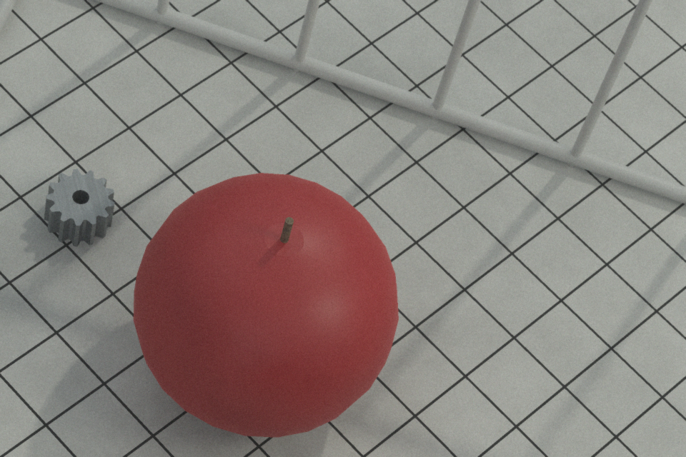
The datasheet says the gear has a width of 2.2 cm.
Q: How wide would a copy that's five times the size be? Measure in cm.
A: That would be 11 cm.
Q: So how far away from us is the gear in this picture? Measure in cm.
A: It's 69.5 cm away.
